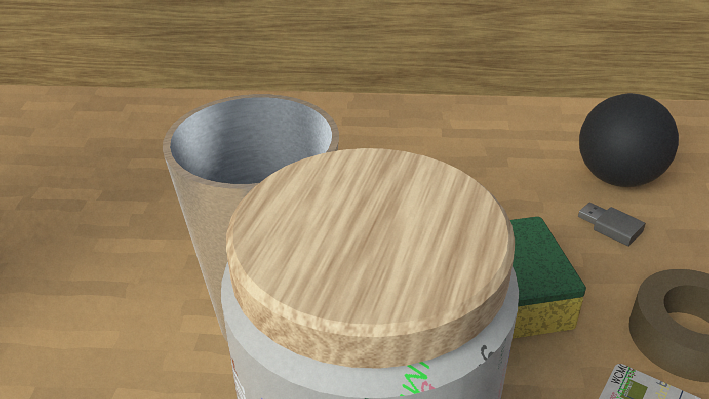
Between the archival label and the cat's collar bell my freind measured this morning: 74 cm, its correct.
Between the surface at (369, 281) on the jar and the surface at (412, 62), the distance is 59.6 cm.
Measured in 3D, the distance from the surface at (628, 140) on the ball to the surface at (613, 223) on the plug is 4.8 cm.
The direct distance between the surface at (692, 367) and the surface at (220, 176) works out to 23.2 cm.
